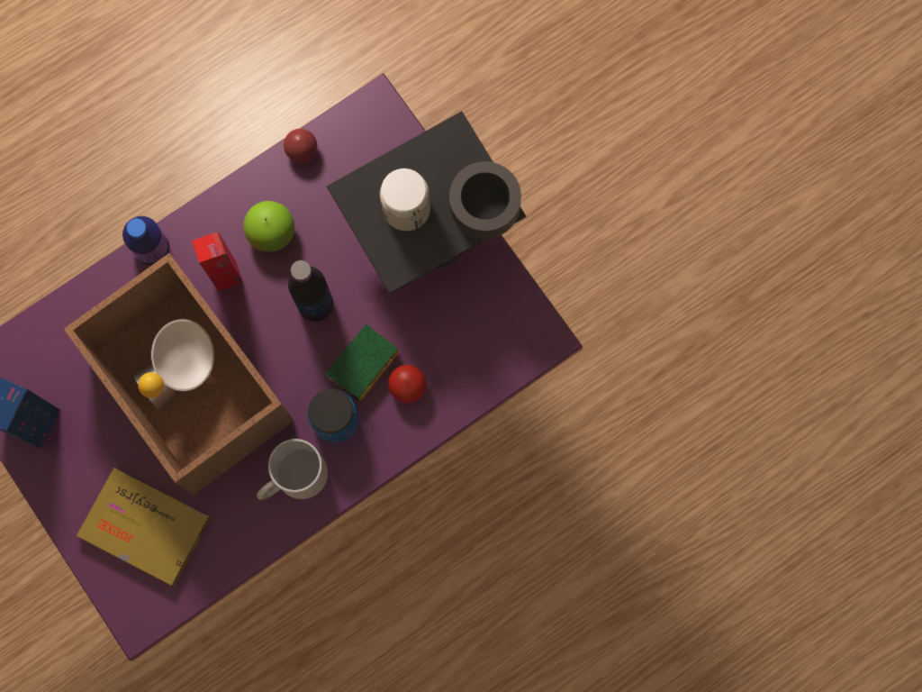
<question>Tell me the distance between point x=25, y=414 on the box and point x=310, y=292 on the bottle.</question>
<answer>Around 48 cm.</answer>
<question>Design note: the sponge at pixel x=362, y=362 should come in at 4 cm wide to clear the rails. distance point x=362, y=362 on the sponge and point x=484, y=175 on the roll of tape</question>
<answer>Around 37 cm.</answer>
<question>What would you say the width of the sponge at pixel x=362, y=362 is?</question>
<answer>Around 7 cm.</answer>
